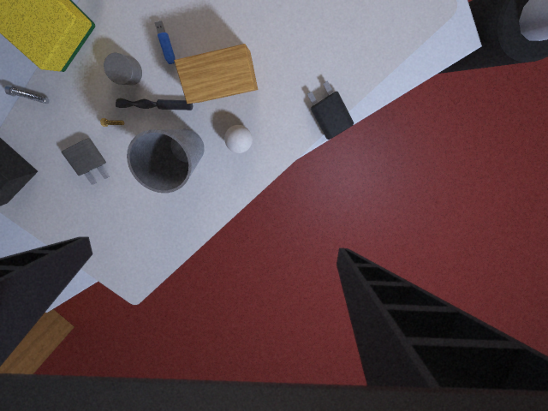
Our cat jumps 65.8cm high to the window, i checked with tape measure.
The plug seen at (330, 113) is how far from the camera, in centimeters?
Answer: 33.7cm
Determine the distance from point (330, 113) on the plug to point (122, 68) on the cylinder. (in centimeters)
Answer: 25.1cm
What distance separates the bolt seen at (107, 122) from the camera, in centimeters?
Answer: 35.6cm
